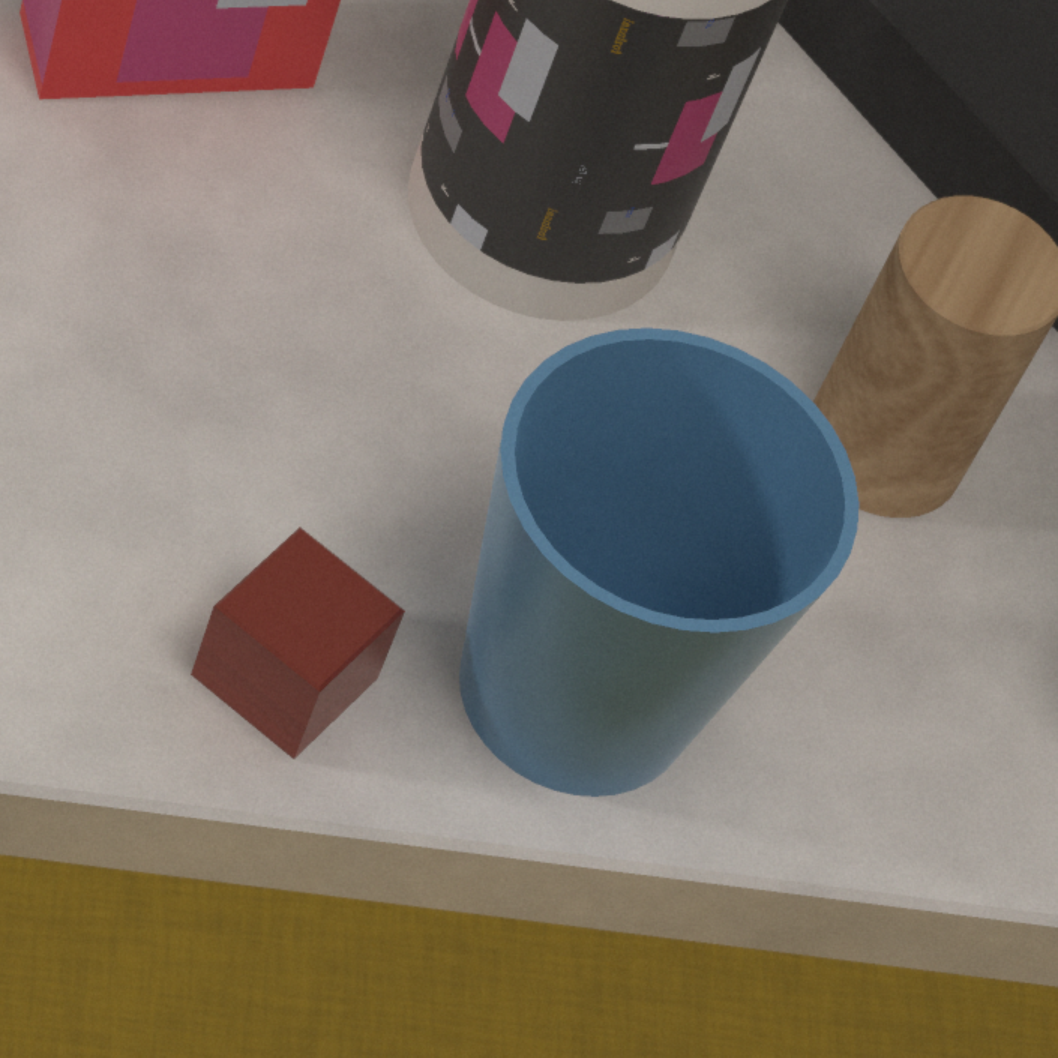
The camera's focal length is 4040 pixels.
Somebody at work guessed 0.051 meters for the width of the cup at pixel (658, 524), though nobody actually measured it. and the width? 0.071 meters.
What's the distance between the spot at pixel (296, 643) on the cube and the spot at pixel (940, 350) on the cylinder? 0.161 meters.
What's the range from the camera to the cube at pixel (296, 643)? 0.868 meters.
